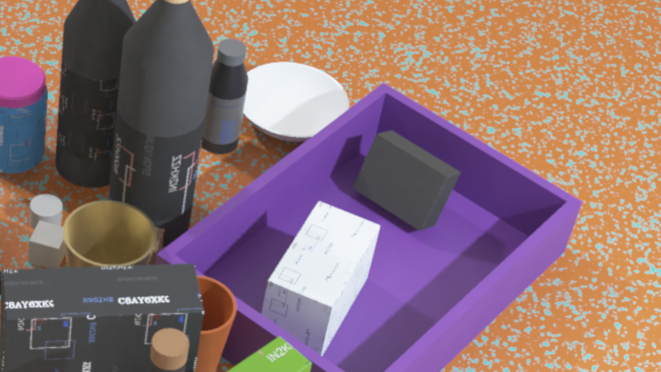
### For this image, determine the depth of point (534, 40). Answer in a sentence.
The distance from the camera to point (534, 40) is 2.13 meters.

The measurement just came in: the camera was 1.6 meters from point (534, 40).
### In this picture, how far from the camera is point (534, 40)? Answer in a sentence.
Relative to the camera, point (534, 40) sits at a depth of 1.6 meters.

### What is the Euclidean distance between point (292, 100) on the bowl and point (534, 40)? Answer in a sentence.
The straight-line distance between point (292, 100) on the bowl and point (534, 40) is 0.26 meters.

